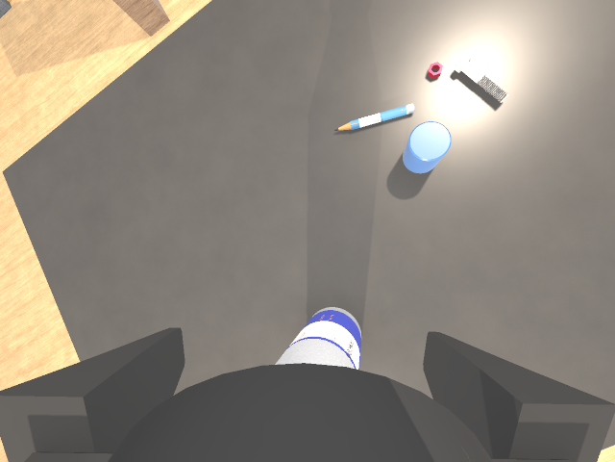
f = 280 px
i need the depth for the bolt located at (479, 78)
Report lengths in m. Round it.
0.28 m.

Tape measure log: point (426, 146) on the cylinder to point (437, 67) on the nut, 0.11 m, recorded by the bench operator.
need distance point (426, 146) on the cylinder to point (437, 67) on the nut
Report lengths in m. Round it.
0.11 m.

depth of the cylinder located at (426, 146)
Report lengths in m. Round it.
0.25 m.

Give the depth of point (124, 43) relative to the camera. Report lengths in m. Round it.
1.39 m.

